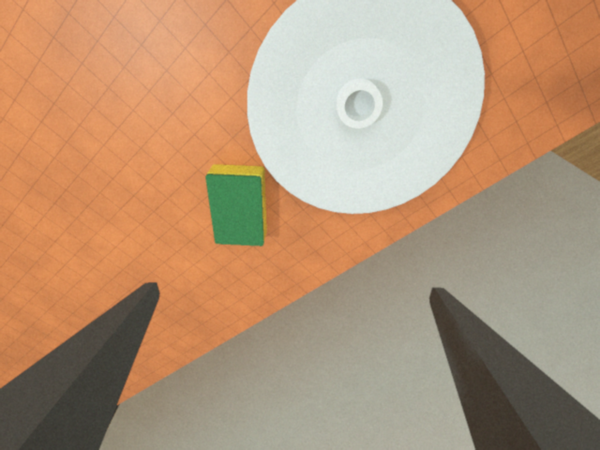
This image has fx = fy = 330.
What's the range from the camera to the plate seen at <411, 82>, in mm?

354

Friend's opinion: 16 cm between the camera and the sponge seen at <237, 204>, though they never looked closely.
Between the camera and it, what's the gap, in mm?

412

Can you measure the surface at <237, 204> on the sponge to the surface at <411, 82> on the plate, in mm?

240

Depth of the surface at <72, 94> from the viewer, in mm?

380

